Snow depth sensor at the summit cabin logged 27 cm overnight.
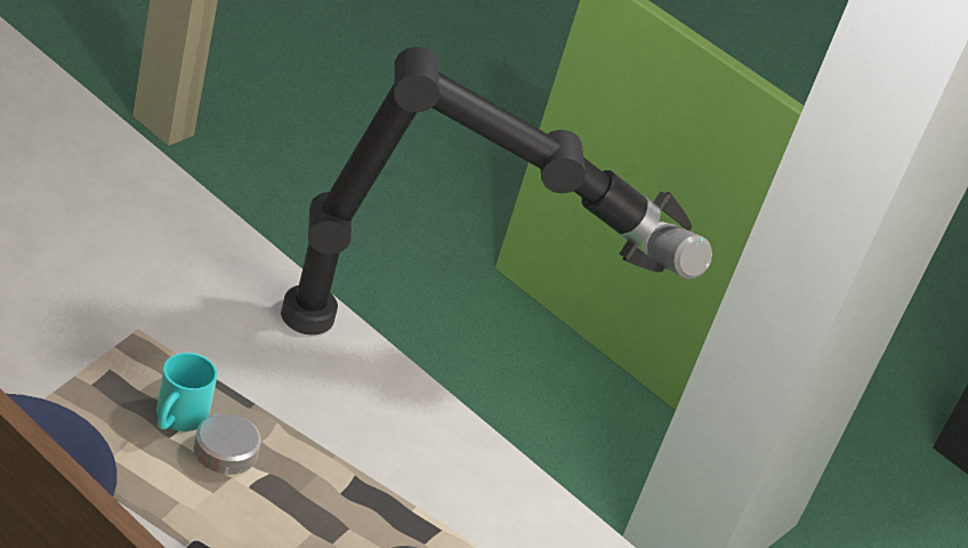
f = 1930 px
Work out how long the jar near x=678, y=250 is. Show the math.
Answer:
Distance from the camera: about 270.0 cm
Opposite edges: (649, 235), (708, 265)
Apparent size = sqrt((708 - 649)^2 + (265 - 235)^2) = 66 px
Real size = distance from the camera * apparent size / focal length = 270.0 * 66 / 1930 = 9.2 cm
